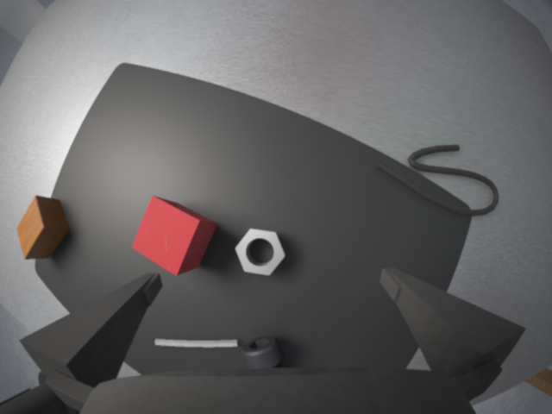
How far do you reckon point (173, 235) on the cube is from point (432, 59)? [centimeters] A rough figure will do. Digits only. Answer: 33
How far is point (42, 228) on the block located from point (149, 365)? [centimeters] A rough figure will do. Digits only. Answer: 18
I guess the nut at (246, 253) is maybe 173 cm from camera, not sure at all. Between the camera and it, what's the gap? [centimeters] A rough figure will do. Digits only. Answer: 17
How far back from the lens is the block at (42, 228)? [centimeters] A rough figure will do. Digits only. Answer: 16
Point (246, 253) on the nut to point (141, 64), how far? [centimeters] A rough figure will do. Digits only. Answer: 25
